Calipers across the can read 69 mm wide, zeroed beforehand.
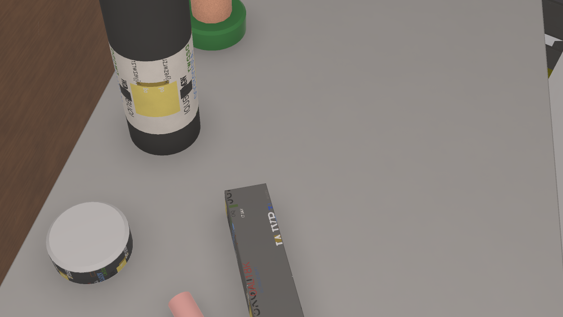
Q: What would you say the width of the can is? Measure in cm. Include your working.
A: True size ≈ 6.9 cm (as stated)
There's nothing to calculate: the width is 6.9 cm.
